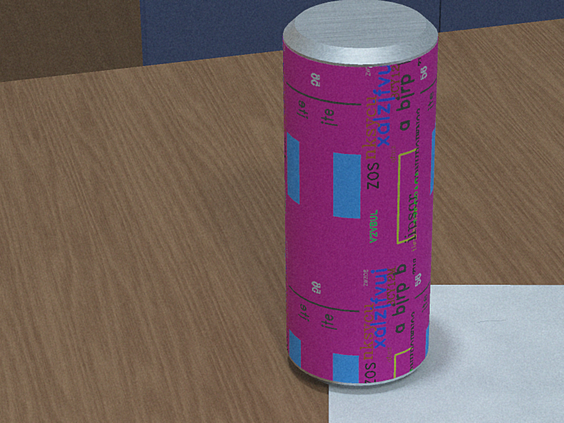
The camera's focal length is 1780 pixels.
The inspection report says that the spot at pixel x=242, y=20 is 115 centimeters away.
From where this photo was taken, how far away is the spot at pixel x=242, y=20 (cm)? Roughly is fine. 115 centimeters
